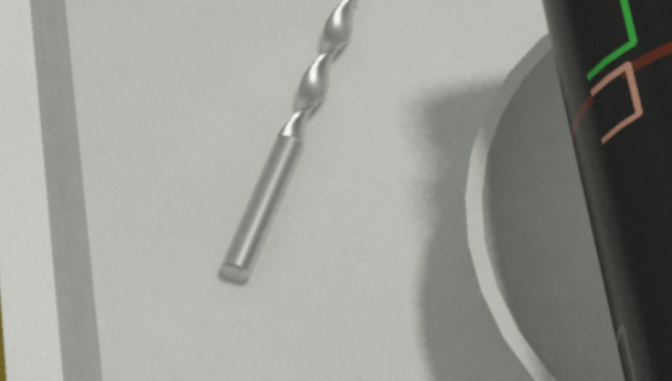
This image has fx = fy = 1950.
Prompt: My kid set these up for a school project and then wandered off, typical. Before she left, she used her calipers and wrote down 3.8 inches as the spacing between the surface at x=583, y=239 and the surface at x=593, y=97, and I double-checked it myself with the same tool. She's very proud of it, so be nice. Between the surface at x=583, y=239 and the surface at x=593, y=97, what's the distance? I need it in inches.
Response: 3.8 inches.

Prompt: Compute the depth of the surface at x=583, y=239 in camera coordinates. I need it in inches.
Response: 20 inches.

